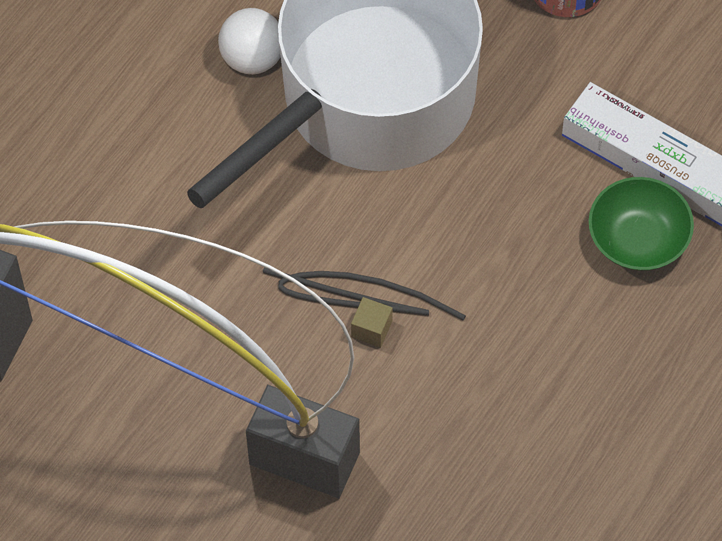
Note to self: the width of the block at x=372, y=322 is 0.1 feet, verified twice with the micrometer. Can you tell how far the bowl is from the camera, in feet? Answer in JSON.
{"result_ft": 8}
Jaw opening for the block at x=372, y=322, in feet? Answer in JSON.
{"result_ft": 0.1}
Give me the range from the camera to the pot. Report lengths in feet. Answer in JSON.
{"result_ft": 8.2}
